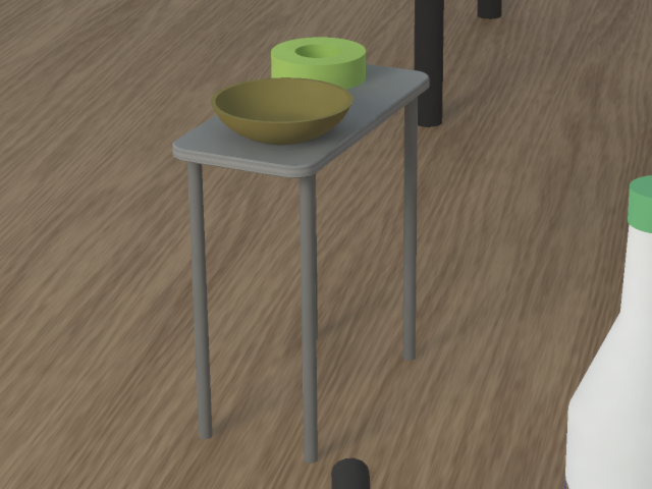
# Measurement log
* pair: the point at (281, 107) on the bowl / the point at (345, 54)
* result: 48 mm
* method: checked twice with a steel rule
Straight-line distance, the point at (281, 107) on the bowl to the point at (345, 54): 48 mm.
